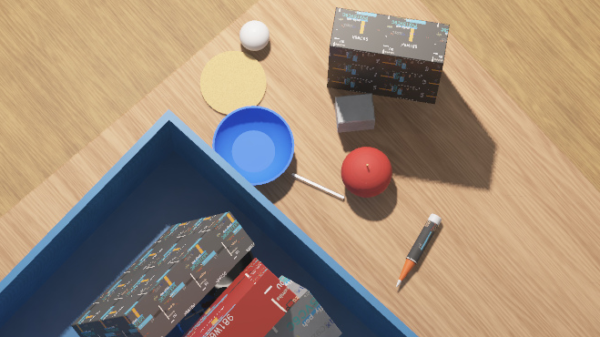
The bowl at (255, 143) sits 3.85 meters from the camera.
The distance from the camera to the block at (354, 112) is 3.8 meters.
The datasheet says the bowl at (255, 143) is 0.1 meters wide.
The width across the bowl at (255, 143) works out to 0.1 meters.
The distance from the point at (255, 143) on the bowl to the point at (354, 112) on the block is 0.14 meters.
